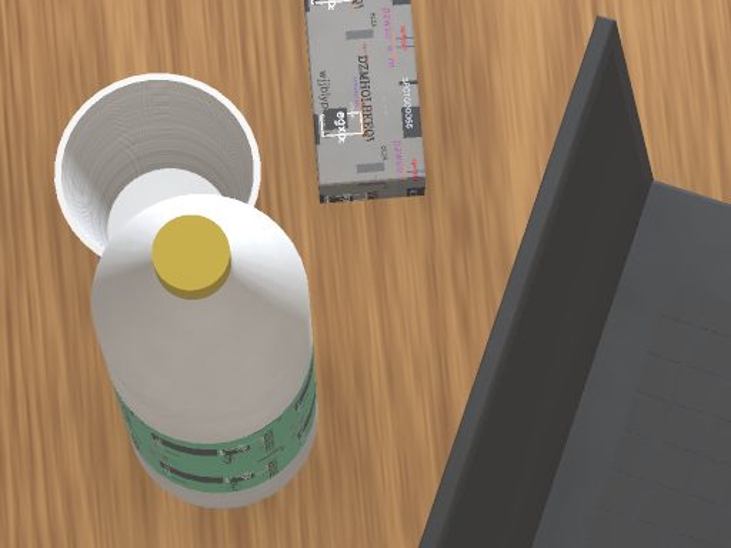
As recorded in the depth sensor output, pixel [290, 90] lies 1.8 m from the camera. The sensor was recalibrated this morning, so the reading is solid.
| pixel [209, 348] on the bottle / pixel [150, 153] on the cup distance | 0.3 m |
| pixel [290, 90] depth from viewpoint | 1.8 m |
